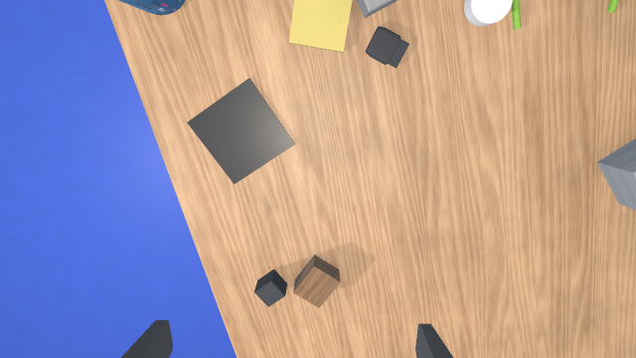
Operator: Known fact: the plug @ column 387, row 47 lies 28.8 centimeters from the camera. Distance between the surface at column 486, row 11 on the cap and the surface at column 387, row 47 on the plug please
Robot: Around 8.4 centimeters
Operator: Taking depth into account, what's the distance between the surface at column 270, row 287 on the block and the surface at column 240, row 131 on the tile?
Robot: Around 16 centimeters
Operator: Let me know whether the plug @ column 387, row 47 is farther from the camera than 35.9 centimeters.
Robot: Nope
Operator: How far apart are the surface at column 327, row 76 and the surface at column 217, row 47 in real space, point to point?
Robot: Around 10.2 centimeters
